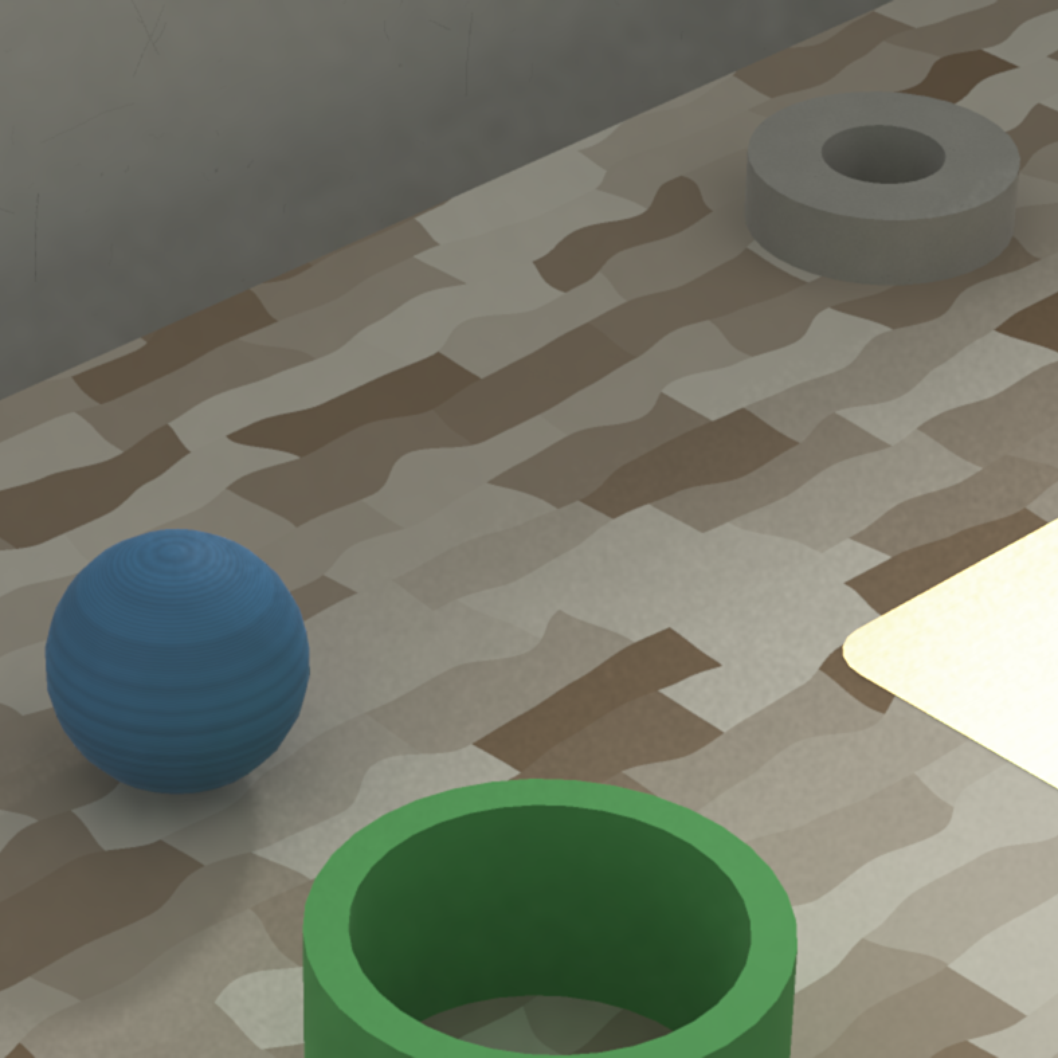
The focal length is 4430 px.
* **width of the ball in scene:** 5.6 cm.
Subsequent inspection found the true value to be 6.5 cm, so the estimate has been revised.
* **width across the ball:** 6.5 cm.
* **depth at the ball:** 107.6 cm.
